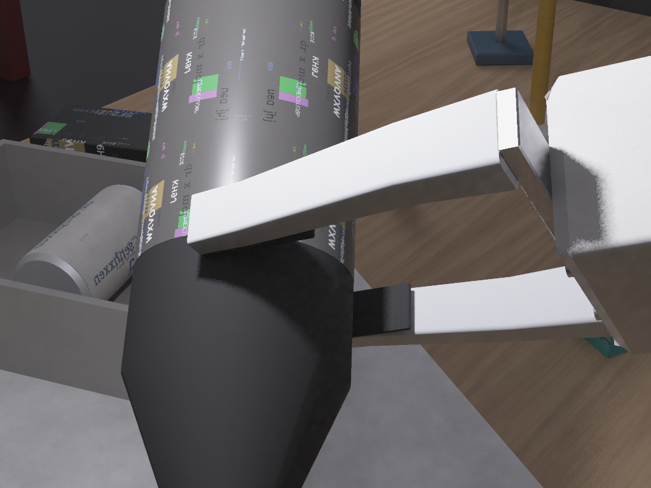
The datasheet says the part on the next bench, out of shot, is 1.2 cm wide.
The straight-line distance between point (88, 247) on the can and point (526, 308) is 50 cm.
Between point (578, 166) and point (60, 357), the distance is 54.3 cm.
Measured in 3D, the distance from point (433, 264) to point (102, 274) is 27.1 cm.
